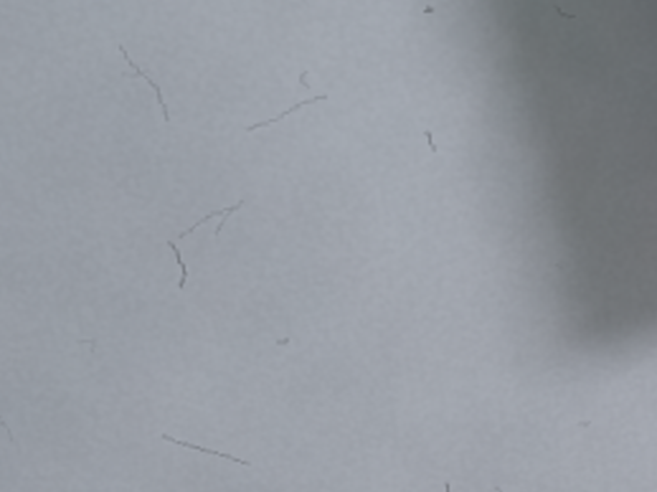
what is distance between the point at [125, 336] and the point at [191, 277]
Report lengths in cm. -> 1
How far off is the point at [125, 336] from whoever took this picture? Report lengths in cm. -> 16.2
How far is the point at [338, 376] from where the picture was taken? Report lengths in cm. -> 16.2
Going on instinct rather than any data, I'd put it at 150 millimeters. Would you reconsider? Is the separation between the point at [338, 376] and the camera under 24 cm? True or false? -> True.
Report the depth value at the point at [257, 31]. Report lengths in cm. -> 14.8
